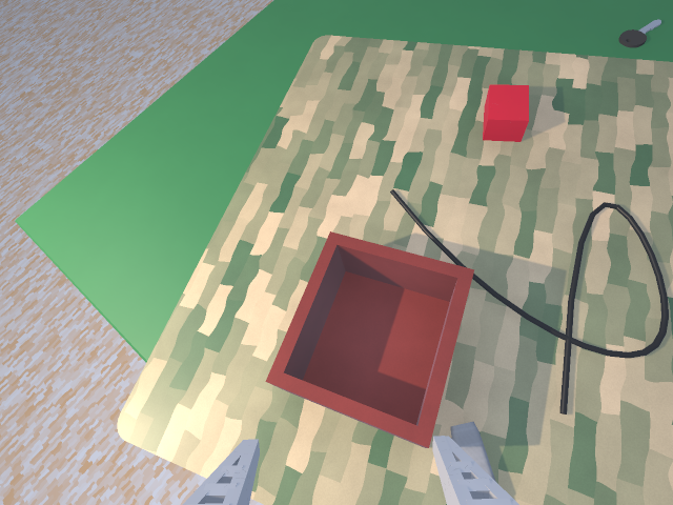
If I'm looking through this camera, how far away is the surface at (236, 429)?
249 mm.
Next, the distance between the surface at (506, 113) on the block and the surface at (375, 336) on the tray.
201 mm.
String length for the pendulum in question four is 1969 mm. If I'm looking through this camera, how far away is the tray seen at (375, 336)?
260 mm.
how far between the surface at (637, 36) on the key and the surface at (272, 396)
434 mm.
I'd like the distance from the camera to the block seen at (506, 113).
301 mm.
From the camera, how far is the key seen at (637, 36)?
344 mm.
